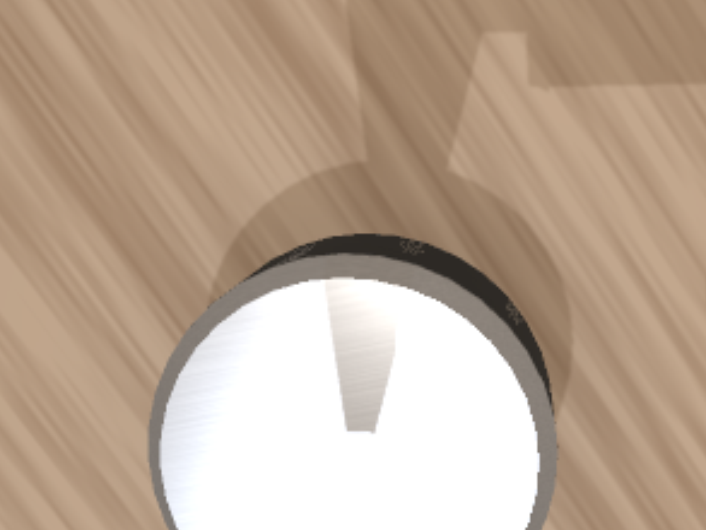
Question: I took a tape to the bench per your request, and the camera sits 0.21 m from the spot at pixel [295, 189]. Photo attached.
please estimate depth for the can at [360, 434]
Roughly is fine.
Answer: ~0.18 m

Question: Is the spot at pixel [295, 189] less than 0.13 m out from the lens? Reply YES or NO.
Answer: NO

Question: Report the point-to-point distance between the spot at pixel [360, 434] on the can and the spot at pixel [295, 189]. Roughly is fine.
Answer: ~0.06 m

